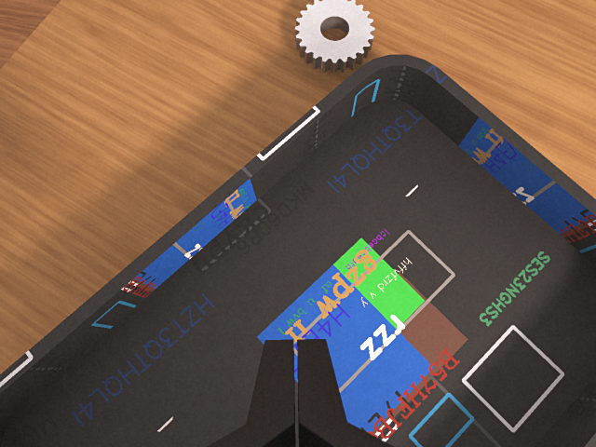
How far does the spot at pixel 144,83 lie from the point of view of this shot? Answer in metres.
0.241 meters
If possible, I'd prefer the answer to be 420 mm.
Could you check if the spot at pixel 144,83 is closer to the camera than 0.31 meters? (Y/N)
Y
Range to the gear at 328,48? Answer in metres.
0.234 meters
